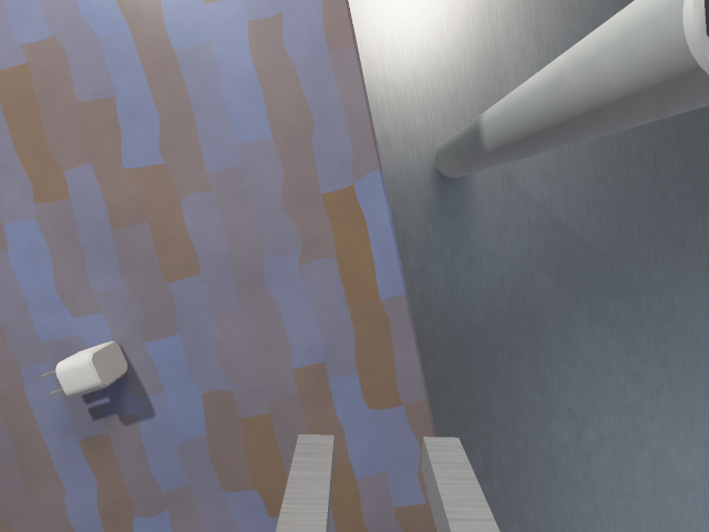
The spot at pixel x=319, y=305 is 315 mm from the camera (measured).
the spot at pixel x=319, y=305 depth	315 mm
